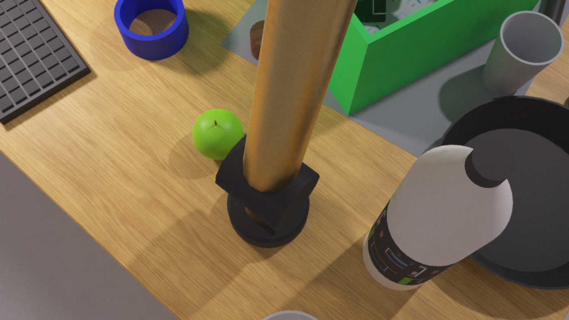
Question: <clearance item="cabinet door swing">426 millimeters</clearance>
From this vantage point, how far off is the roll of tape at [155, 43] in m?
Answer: about 0.728m

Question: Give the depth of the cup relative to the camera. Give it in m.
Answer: about 0.732m

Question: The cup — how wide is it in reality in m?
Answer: about 0.073m

